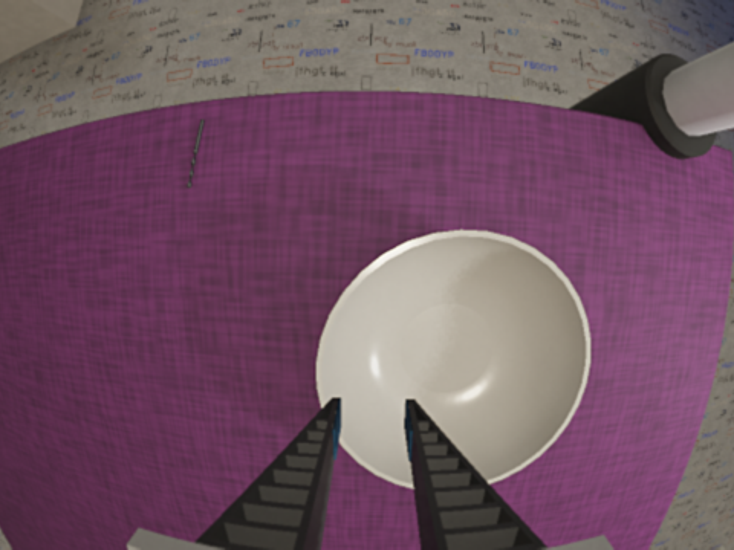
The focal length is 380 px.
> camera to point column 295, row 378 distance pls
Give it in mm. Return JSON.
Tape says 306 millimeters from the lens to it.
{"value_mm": 306}
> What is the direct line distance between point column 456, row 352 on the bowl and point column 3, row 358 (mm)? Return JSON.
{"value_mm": 547}
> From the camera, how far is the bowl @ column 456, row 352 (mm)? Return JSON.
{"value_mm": 294}
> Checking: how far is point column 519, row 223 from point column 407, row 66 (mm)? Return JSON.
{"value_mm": 1213}
